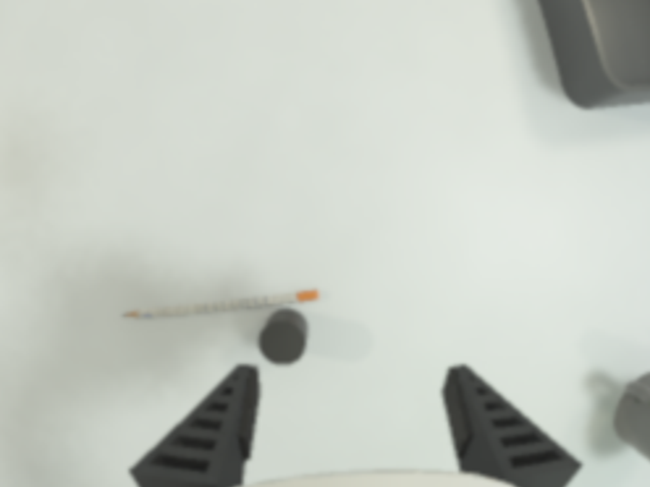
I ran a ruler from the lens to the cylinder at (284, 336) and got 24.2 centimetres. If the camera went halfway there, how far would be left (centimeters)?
12.1 centimetres
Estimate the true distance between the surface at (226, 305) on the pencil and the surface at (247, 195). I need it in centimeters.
6.9 centimetres
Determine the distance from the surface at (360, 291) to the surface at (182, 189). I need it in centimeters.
12.8 centimetres
